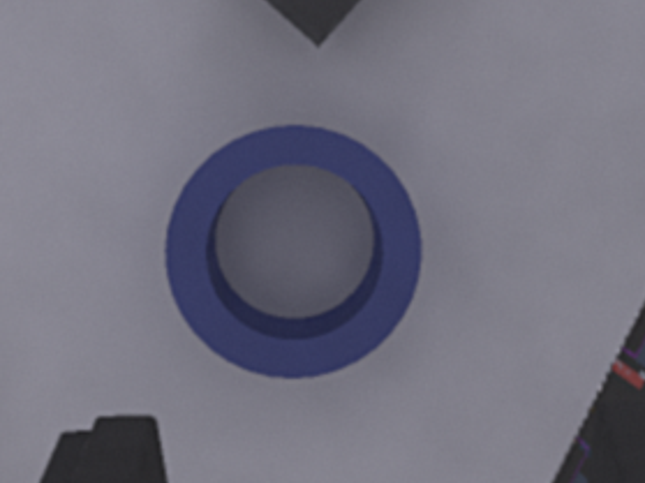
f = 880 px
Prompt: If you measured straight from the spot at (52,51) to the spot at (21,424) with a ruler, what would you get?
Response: 17.6 cm

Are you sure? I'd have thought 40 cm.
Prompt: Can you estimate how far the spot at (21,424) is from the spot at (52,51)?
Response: 17.6 cm

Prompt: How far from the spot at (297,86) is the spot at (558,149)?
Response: 13.3 cm

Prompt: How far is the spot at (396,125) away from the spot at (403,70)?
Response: 2.7 cm

